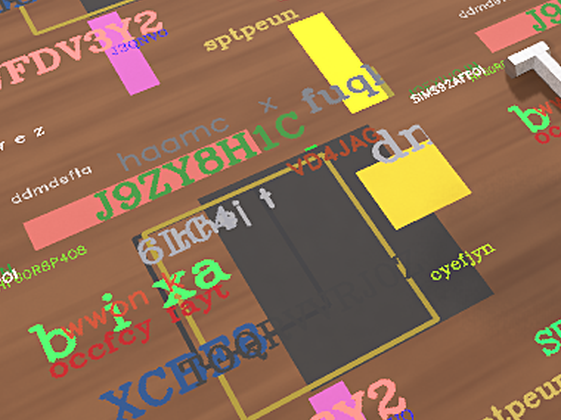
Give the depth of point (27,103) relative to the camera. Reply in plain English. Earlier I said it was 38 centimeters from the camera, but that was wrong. The distance from the camera to point (27,103) is 32.9 centimeters.
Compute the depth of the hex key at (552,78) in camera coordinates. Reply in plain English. Seen from the camera, the hex key at (552,78) lies at a depth of 31.3 centimeters.
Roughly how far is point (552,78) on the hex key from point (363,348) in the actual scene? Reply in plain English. The 3D distance between point (552,78) on the hex key and point (363,348) comes to 12 centimeters.
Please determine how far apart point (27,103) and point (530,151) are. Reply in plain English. Measured point to point, point (27,103) and point (530,151) are 17.1 centimeters apart.
